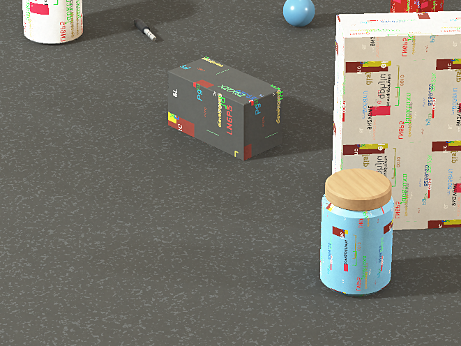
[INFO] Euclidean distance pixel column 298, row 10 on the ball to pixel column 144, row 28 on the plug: 0.2 meters.
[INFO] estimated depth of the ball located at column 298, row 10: 2.42 meters.
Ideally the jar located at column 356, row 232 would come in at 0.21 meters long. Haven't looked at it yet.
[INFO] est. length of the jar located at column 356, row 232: 0.12 meters.
